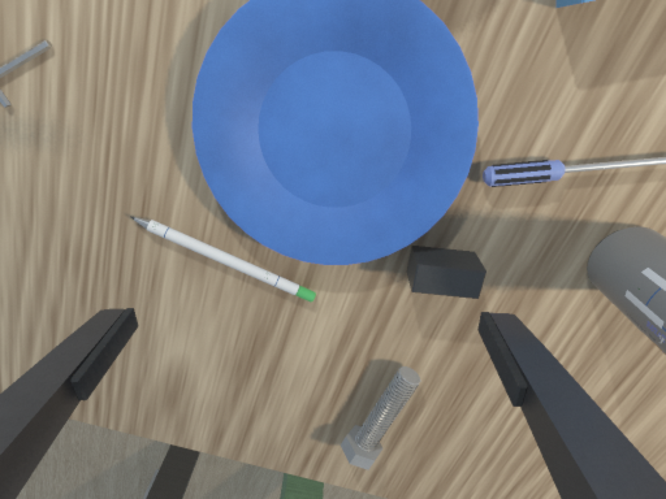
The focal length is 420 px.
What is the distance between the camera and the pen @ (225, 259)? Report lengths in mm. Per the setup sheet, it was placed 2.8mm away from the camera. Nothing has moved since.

2.8mm can't be right. It looks like about 307mm.

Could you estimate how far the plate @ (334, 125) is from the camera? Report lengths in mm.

~267mm

